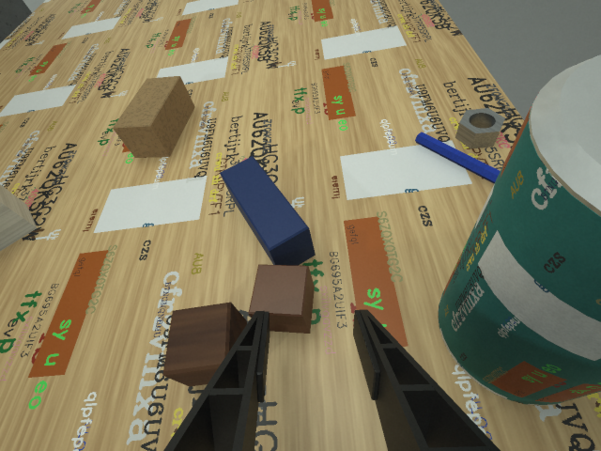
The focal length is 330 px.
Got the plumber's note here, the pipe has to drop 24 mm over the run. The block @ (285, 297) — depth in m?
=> 0.157
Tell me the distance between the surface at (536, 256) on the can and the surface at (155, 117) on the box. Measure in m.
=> 0.264
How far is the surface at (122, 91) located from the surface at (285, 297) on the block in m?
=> 0.328
